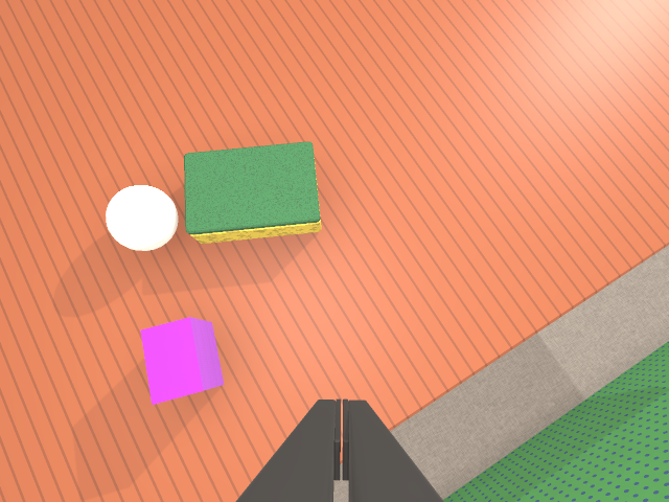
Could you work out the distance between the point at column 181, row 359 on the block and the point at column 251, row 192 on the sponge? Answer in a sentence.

A straight line from the point at column 181, row 359 on the block to the point at column 251, row 192 on the sponge would be 10.9 centimetres long.

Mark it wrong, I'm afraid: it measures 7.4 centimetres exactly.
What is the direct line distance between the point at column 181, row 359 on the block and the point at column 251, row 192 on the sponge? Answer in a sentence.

In the real scene, the point at column 181, row 359 on the block and the point at column 251, row 192 on the sponge are separated by 7.4 centimetres, point to point.

